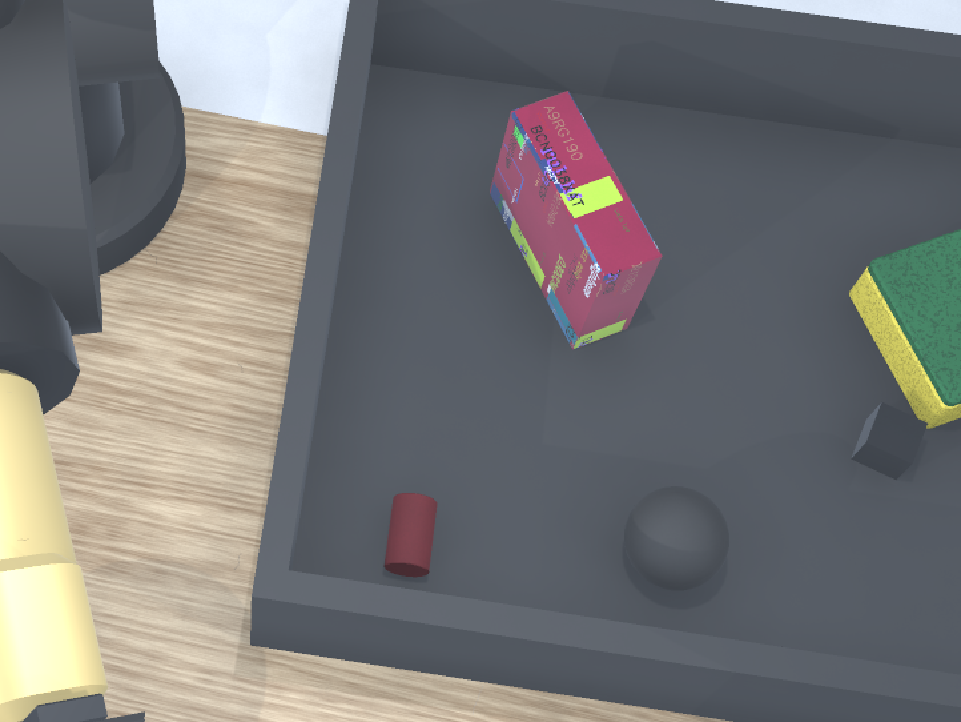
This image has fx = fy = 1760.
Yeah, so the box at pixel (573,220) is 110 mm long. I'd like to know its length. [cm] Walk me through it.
Real size = 11.0 cm (from the question)
There's nothing to calculate: the length is 11.0 cm.
